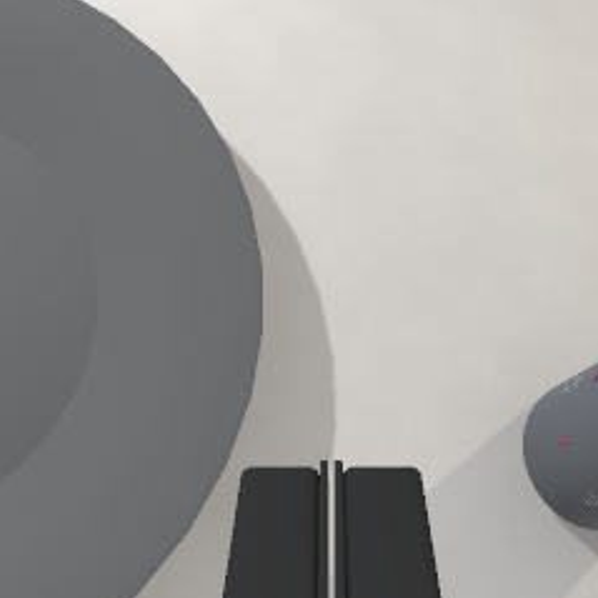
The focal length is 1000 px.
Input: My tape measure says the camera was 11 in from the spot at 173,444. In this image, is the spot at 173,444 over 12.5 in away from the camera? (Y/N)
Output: N
